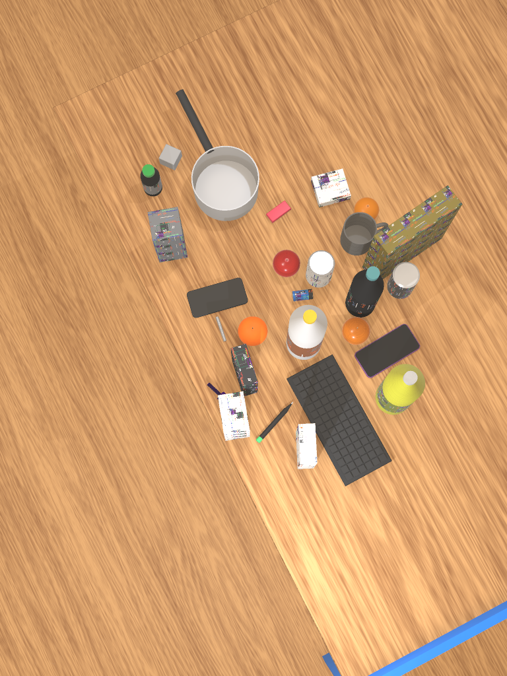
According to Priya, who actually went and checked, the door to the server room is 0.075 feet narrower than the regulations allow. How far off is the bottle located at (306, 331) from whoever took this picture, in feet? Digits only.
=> 8
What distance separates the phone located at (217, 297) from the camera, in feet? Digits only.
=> 9
